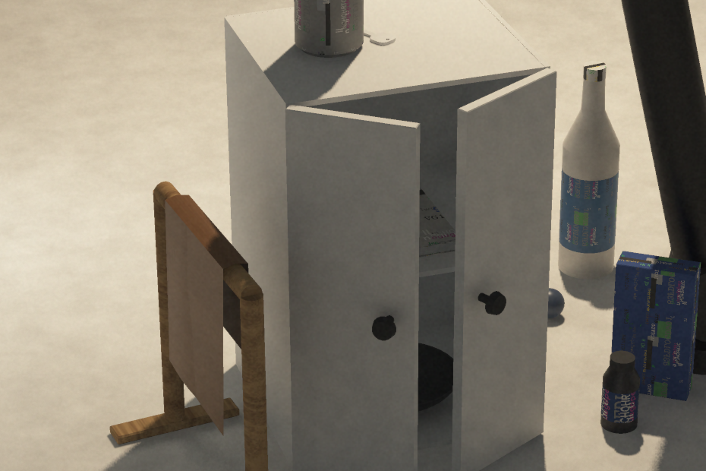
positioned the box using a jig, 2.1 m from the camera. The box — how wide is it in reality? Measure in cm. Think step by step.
Depth ≈ 210.0 cm (from the question)
Edges: (612, 322), (695, 328)
Size in the image = sqrt((695 - 612)^2 + (328 - 322)^2) = 83 px
Focal length ≈ 2320 px
Actual size = depth * size in the image / focal length = 210.0 * 83 / 2320 = 7.5 cm
